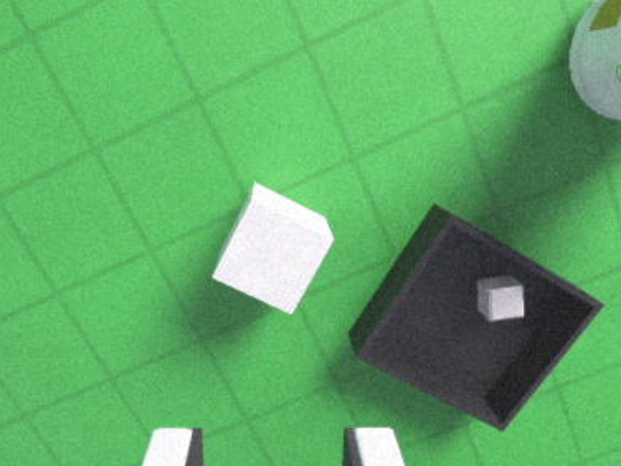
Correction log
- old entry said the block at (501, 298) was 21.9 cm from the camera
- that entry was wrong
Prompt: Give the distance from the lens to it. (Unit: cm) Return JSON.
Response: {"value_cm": 26.7}

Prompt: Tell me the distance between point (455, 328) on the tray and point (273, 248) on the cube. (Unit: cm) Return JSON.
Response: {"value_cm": 12.2}

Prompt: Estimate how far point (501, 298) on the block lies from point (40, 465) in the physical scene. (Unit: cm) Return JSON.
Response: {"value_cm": 28.3}

